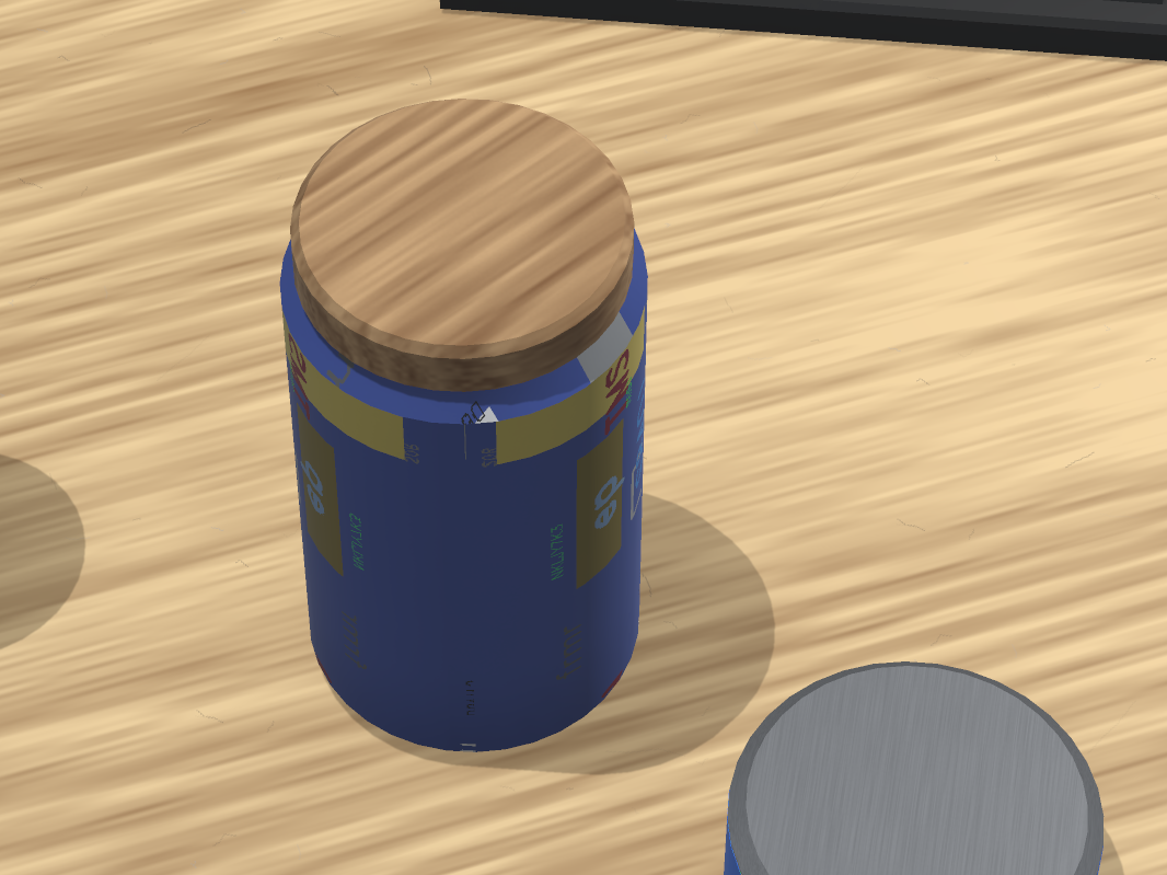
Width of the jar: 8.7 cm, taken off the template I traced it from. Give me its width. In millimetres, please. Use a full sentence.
The width across the jar works out to 87 mm.
